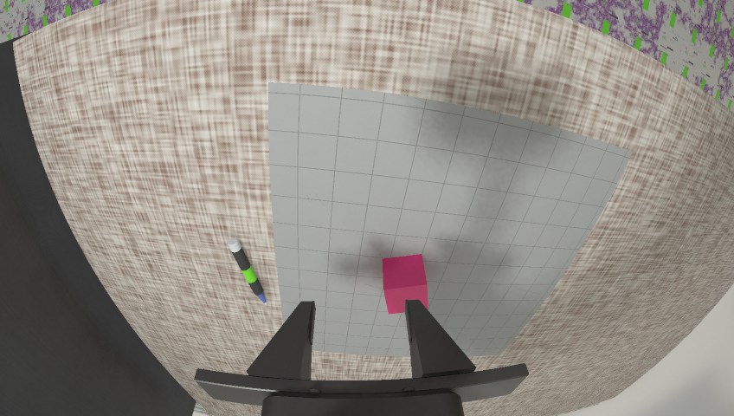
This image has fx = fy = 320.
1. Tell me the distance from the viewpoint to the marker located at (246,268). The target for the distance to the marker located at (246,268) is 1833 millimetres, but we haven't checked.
Seen from the camera, the marker located at (246,268) lies at a depth of 294 millimetres.
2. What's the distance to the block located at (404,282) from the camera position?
Relative to the camera, the block located at (404,282) sits at a depth of 269 millimetres.
